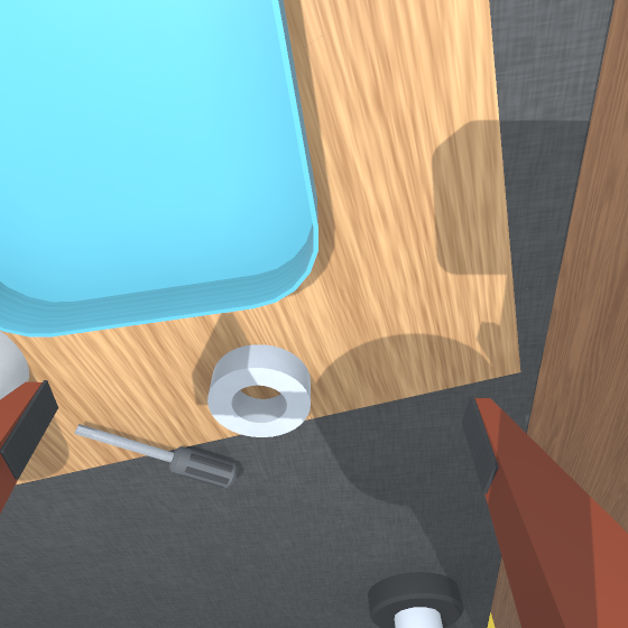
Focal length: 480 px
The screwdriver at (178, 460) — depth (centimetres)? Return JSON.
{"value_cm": 31.7}

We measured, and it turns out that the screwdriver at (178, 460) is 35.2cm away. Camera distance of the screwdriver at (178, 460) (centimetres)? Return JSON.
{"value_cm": 35.2}

